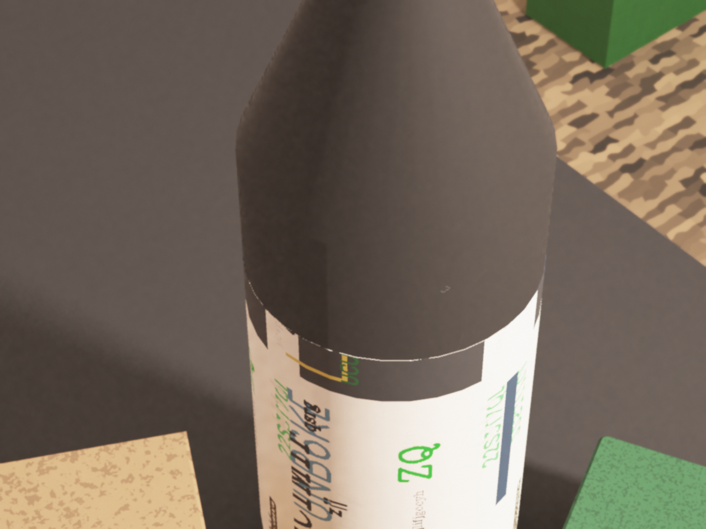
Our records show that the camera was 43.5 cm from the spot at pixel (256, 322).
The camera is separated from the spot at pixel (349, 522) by 46.2 cm.
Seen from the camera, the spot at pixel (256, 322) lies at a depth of 43.5 cm.
